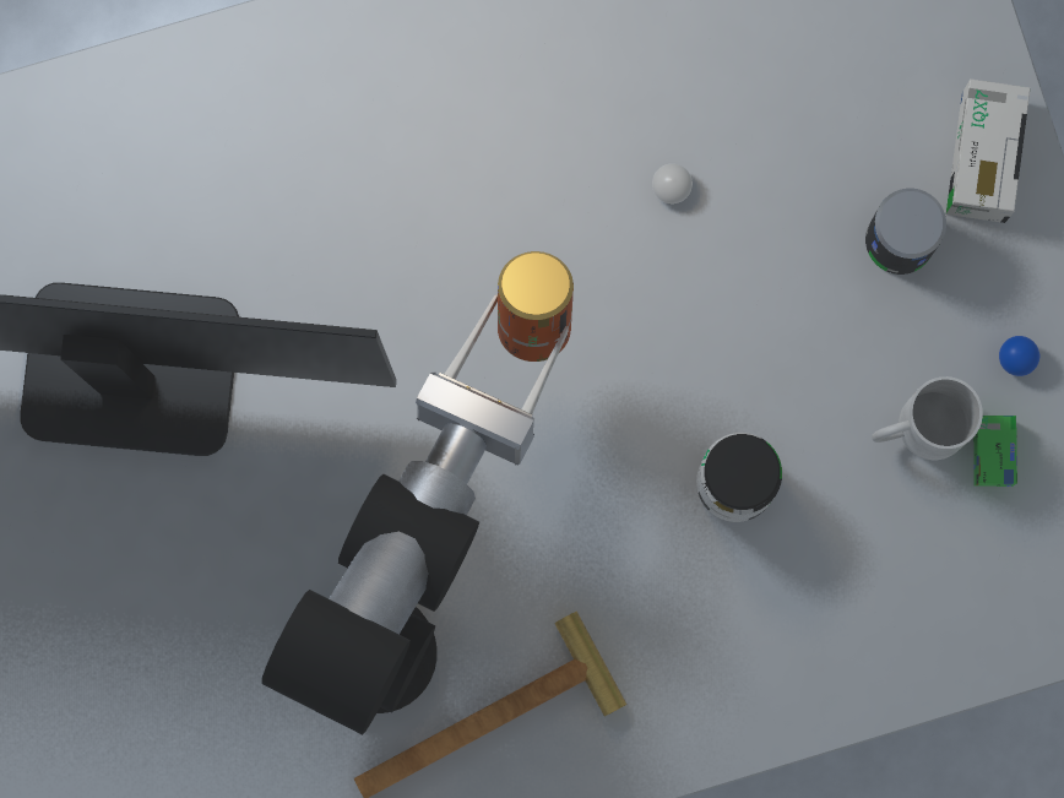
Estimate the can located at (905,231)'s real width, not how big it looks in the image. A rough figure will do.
Looks like 7 cm.
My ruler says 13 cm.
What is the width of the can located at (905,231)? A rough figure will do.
13 cm, as you mentioned.
